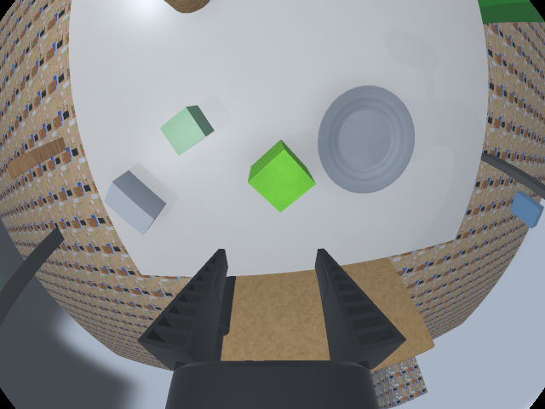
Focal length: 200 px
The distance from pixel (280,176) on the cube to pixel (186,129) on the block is 11.6 cm.
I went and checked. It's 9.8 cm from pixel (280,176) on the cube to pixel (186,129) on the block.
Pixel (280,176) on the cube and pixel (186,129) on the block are 9.8 cm apart.
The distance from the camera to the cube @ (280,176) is 18.3 cm.
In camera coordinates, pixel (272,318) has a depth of 49.1 cm.
